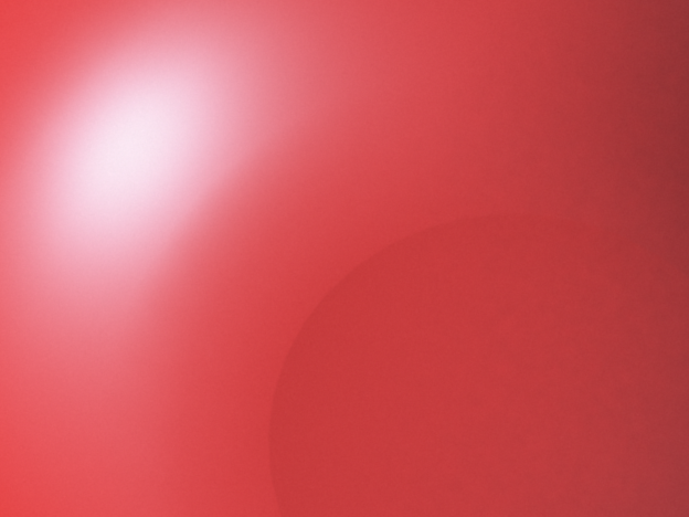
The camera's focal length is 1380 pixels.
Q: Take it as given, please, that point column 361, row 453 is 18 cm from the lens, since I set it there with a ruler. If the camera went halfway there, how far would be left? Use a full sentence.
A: Going by the figure you gave, it's 9 cm.
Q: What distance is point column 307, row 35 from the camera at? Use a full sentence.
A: Point column 307, row 35 has a depth from the camera of 19.6 cm.
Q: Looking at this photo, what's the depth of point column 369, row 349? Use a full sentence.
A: Relative to the camera, point column 369, row 349 sits at a depth of 18.7 cm.
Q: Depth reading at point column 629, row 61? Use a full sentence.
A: The z-distance from the camera to point column 629, row 61 is 19.6 cm.
